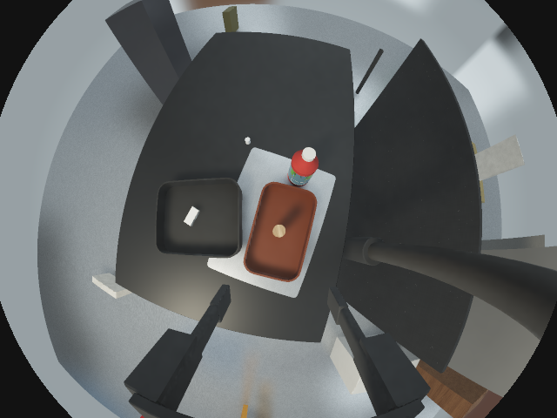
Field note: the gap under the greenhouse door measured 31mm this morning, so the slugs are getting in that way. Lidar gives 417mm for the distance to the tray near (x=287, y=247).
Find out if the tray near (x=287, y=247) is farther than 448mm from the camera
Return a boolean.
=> False
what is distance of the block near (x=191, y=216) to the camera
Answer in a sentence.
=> The block near (x=191, y=216) sits 405mm from the camera.
